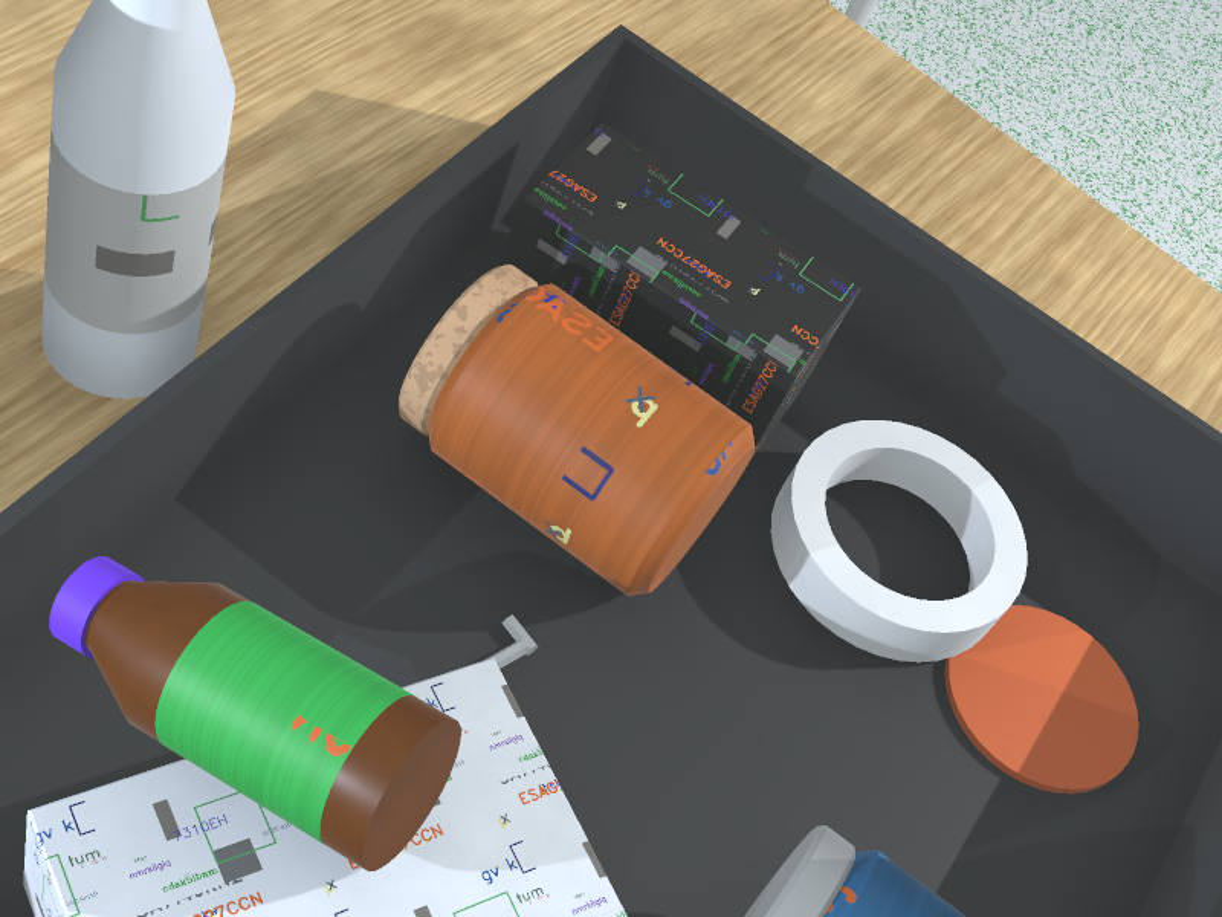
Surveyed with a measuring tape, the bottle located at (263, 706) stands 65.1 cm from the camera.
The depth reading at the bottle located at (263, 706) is 65.1 cm.
